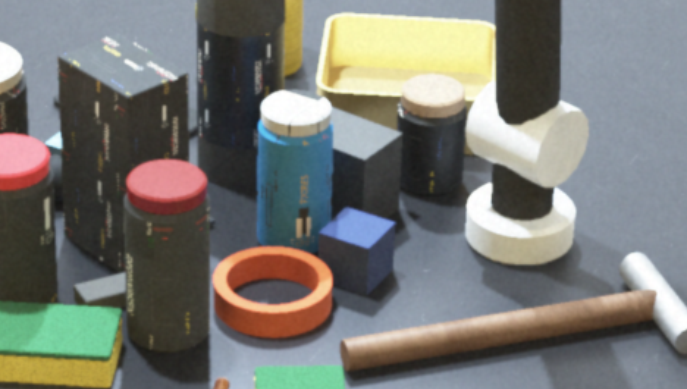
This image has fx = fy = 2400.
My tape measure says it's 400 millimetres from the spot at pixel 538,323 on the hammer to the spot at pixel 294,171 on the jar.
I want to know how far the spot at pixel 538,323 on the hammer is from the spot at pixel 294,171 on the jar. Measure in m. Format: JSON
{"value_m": 0.4}
